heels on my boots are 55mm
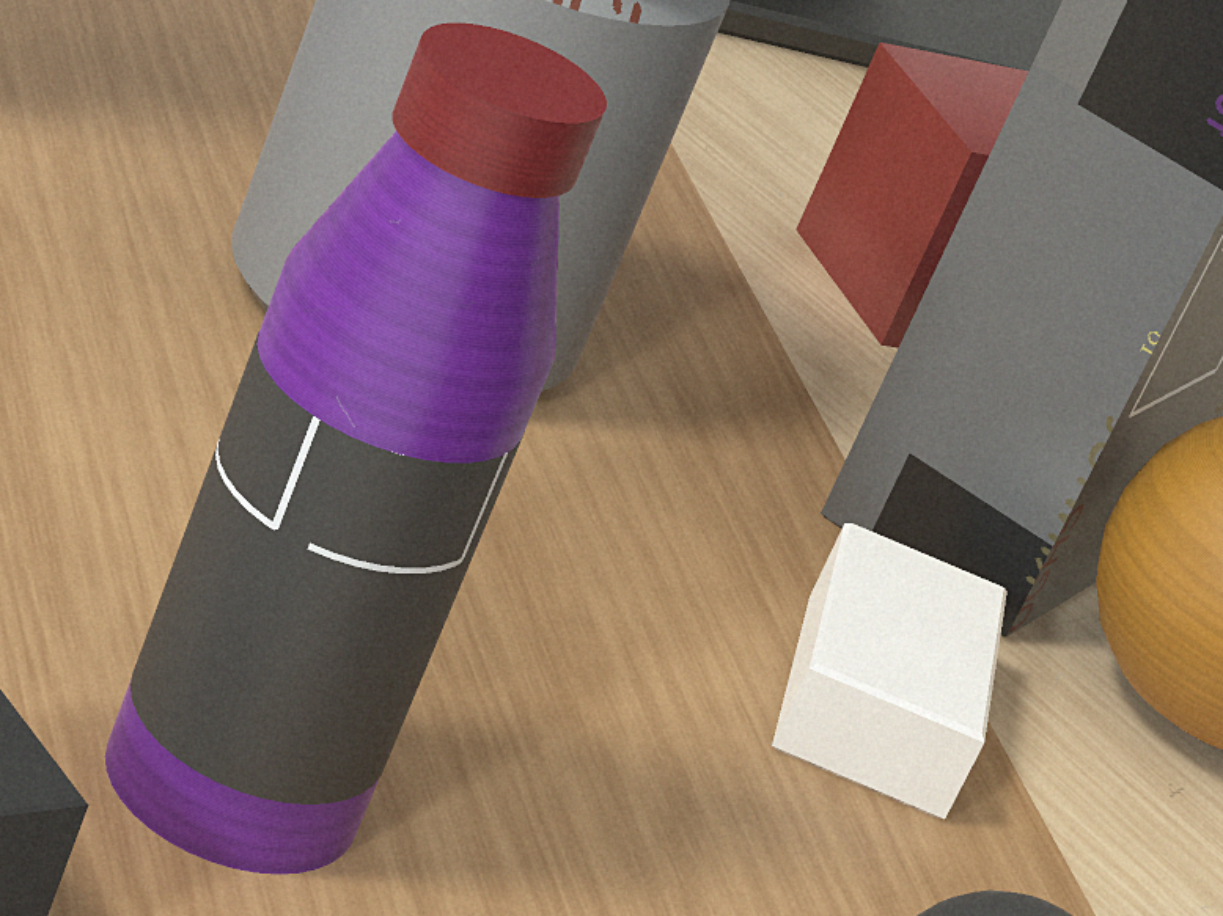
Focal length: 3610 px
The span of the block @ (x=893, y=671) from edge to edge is 38mm.
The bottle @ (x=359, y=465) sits 554mm from the camera.
